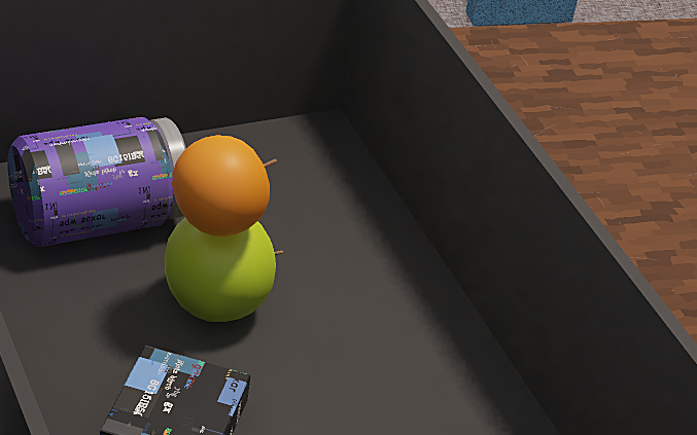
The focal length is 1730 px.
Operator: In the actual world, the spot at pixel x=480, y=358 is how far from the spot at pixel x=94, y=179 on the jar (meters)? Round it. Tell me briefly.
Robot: ~0.31 m
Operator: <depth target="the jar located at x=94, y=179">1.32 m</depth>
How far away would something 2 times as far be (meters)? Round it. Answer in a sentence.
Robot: Going by the figure you gave, it's 2.64 m.
